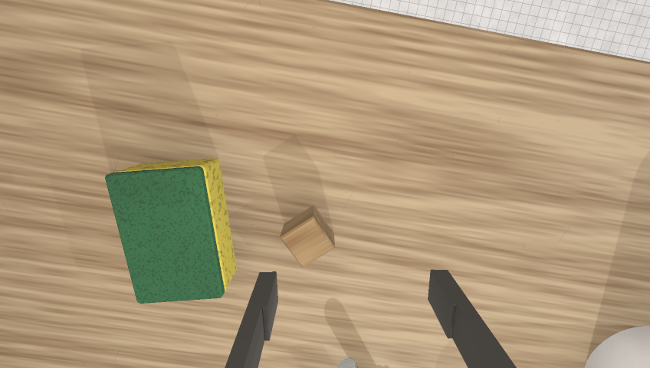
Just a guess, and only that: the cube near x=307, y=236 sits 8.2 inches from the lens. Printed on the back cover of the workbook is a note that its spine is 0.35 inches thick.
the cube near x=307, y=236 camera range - 7.7 inches
